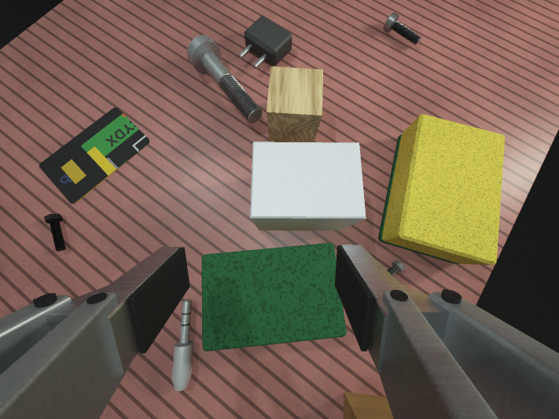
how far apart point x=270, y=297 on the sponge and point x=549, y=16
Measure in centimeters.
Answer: 42.3 cm
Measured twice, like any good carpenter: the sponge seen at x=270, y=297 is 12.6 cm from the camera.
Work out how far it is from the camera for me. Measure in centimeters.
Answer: 12.6 cm
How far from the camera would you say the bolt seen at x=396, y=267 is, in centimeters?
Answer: 15.9 cm
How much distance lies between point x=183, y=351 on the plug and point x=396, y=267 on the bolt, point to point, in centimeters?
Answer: 15.9 cm
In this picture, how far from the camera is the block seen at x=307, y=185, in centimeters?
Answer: 12.2 cm
